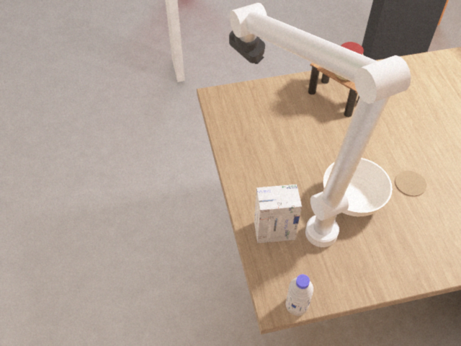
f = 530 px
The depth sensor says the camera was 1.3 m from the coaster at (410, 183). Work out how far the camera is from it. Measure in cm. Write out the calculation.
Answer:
Distance ≈ 130.0 cm, as given
No estimate is needed, so the answer is 130.0 cm.
